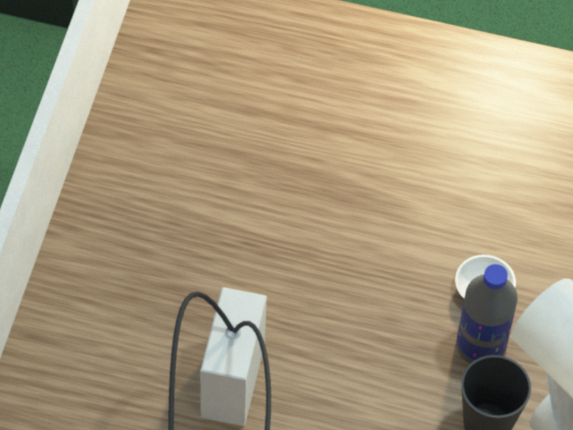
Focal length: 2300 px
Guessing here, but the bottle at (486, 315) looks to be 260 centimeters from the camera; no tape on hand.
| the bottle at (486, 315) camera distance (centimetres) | 296 |
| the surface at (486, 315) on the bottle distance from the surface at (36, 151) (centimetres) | 62 |
